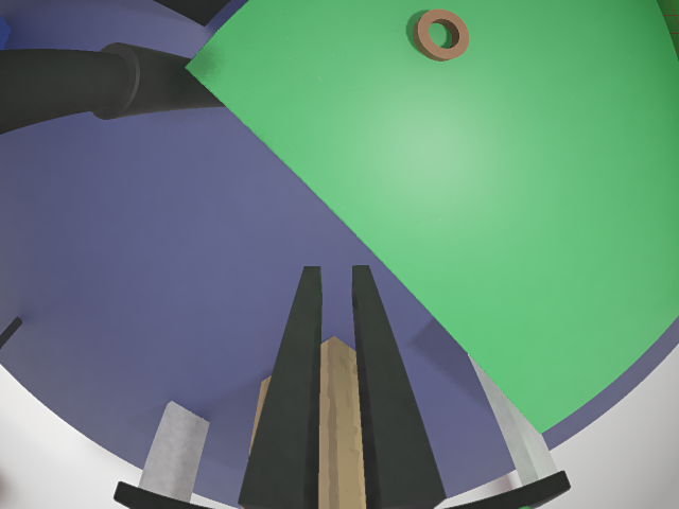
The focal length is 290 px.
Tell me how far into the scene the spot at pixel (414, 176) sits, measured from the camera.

30.2 centimeters.

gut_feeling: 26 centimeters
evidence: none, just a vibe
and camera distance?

30.2 centimeters.

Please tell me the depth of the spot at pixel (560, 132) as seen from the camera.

27.2 centimeters.

